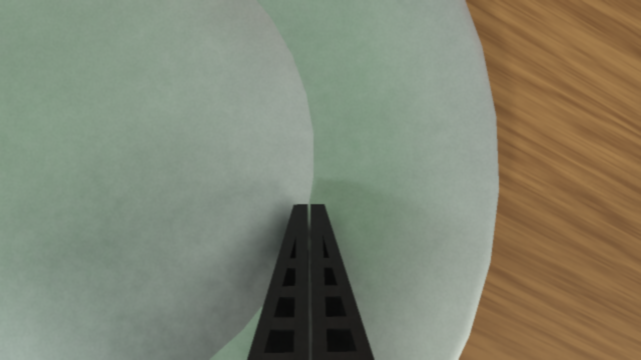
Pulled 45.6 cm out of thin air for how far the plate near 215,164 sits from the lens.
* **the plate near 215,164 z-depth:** 16.5 cm
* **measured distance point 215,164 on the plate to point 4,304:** 6.8 cm
